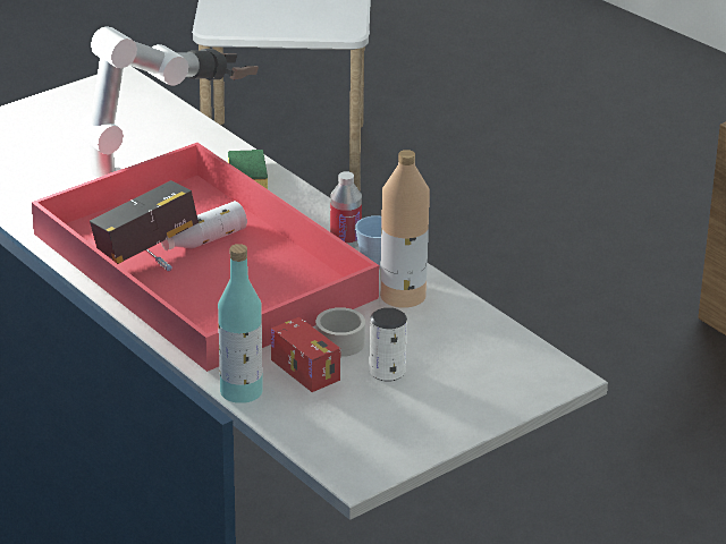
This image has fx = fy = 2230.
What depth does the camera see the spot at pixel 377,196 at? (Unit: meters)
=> 5.78 m
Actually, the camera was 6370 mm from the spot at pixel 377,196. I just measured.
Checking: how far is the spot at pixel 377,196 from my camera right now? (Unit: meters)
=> 6.37 m
